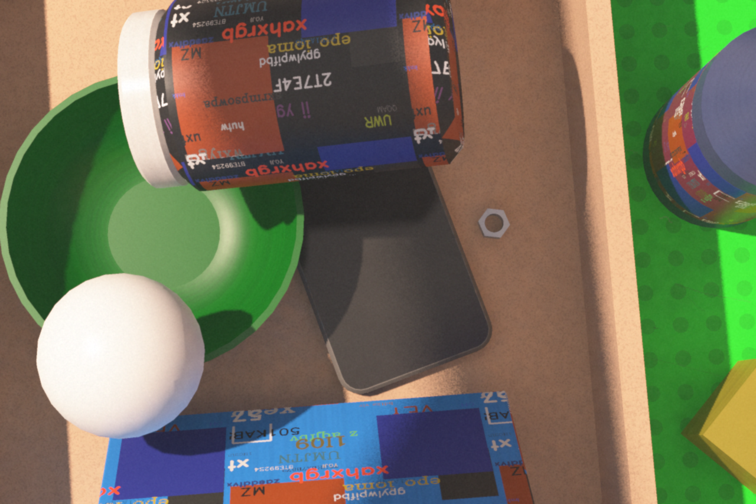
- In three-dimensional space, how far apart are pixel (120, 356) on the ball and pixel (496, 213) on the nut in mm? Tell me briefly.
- About 202 millimeters, straight-line.
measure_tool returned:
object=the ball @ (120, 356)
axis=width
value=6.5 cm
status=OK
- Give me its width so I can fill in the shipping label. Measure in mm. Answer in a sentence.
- You said it's 65 millimeters.
